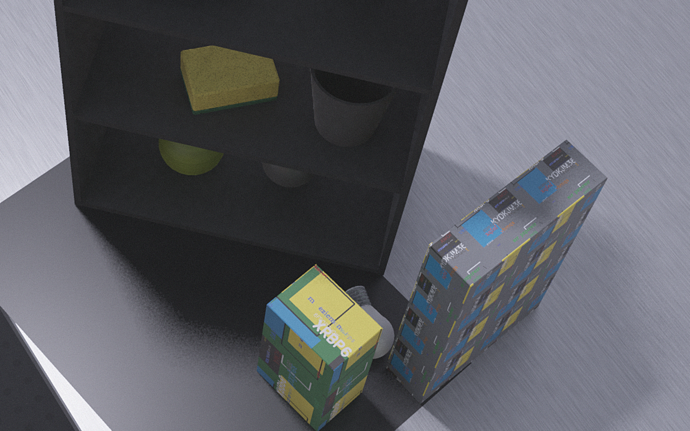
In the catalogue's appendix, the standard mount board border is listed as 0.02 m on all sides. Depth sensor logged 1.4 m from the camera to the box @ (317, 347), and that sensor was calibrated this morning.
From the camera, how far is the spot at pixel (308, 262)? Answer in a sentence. The z-distance from the camera to the spot at pixel (308, 262) is 1.64 m.
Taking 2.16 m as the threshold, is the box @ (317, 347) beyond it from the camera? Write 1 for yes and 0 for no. 0
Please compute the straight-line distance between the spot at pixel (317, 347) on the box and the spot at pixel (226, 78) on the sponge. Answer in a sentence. The segment joining the spot at pixel (317, 347) on the box and the spot at pixel (226, 78) on the sponge has a length of 0.3 m.
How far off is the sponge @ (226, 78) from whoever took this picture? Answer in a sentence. The sponge @ (226, 78) has a depth from the camera of 1.48 m.
